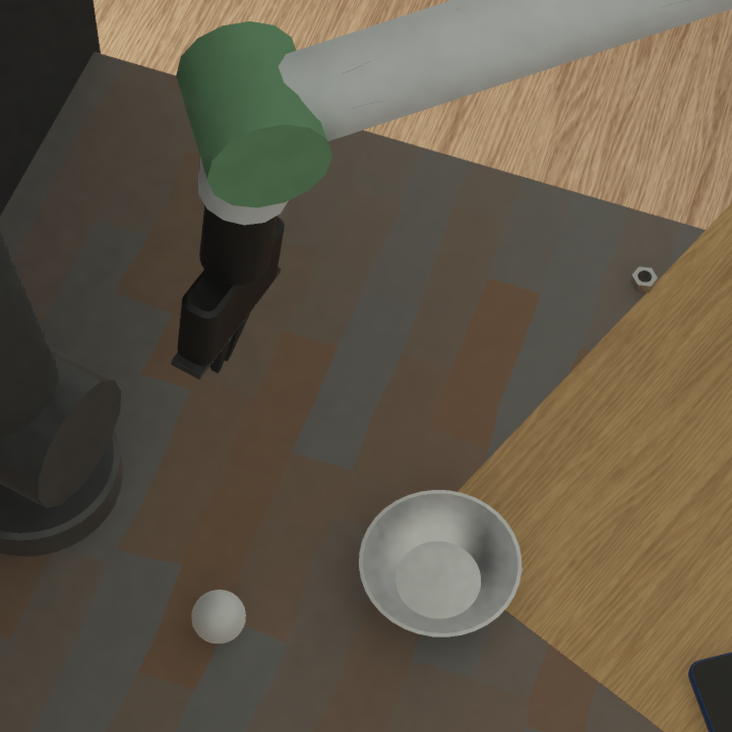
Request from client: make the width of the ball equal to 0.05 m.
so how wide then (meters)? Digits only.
0.04

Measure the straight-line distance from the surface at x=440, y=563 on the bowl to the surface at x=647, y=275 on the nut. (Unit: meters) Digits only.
0.33

